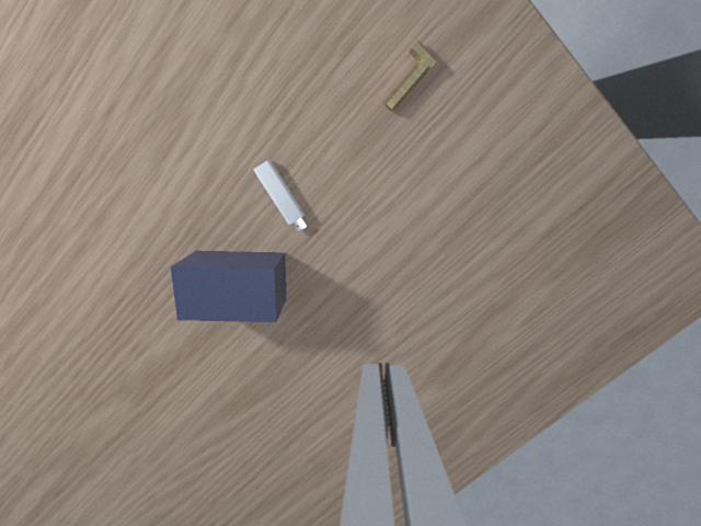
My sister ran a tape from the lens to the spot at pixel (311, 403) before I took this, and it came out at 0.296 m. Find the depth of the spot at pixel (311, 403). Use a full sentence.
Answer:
Along the camera's viewing axis, the spot at pixel (311, 403) is 0.296 m out.
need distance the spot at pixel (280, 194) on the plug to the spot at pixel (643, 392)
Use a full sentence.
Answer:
The 3D distance between the spot at pixel (280, 194) on the plug and the spot at pixel (643, 392) comes to 1.514 m.
